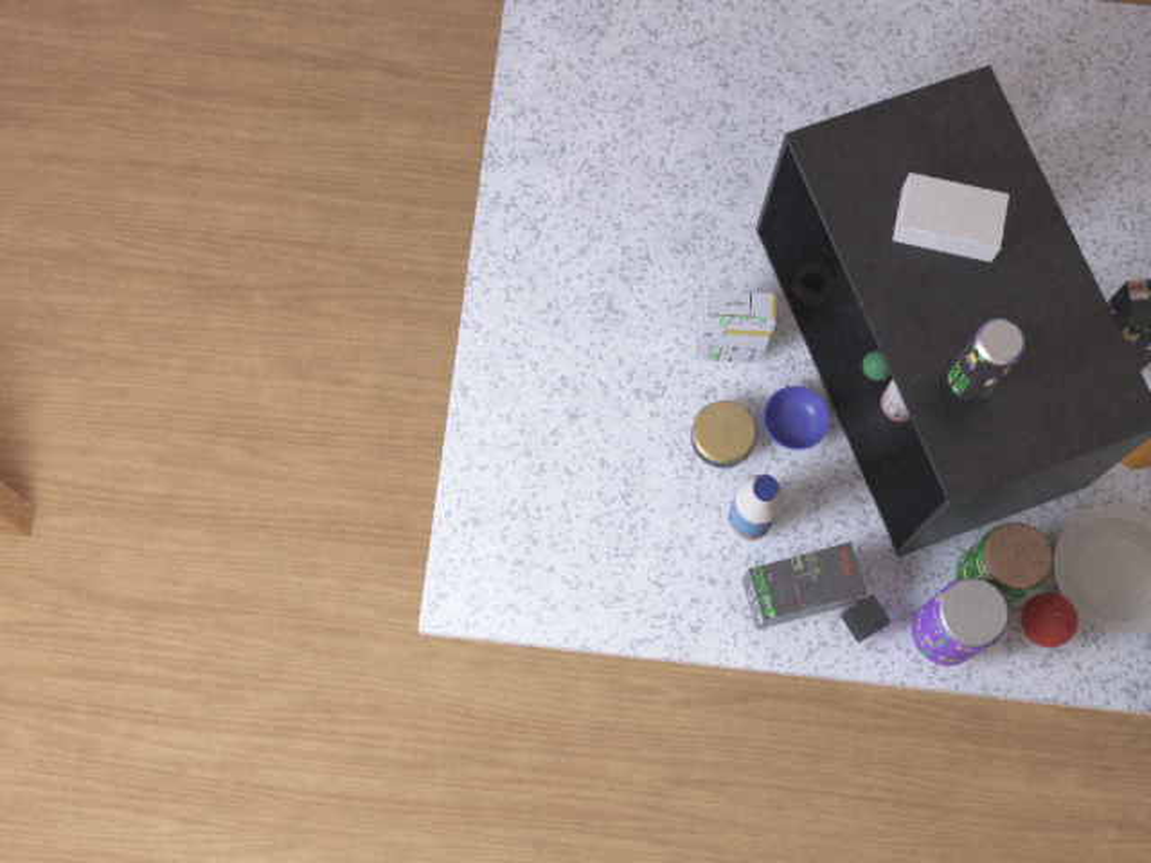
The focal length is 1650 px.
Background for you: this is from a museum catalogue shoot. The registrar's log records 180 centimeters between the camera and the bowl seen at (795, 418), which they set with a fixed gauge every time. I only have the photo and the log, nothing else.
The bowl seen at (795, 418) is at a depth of 180 centimeters.
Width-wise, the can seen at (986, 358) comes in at 4 centimeters.
